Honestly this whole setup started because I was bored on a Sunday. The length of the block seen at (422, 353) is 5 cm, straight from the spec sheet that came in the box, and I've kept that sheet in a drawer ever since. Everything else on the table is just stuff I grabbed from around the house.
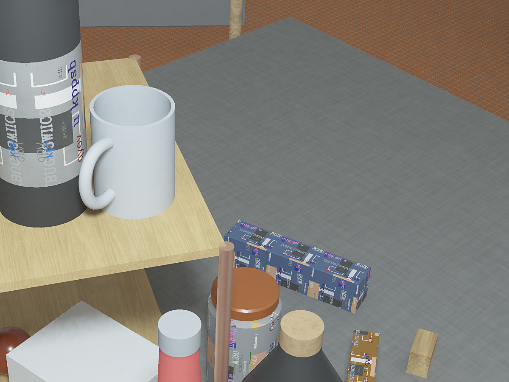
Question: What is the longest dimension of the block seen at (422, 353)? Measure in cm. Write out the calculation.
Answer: Actual size ~ 5.0 cm (as stated)
Answer: 5.0 cm
